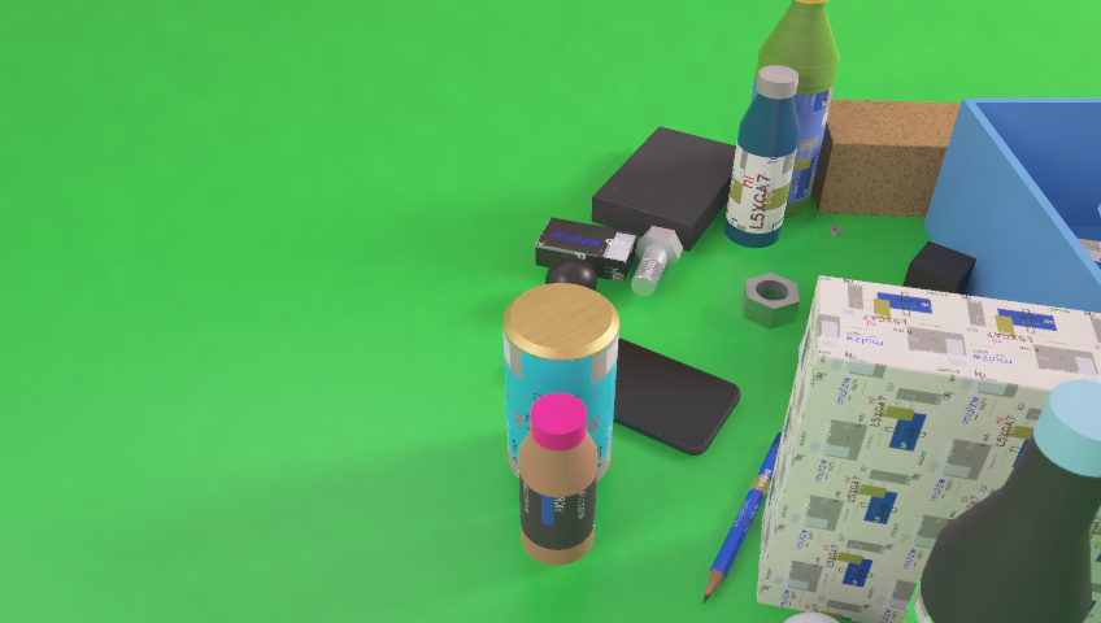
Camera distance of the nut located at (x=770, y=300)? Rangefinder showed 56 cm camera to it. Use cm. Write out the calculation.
Distance: about 56.0 cm (as stated)
So the depth is 56.0 cm.
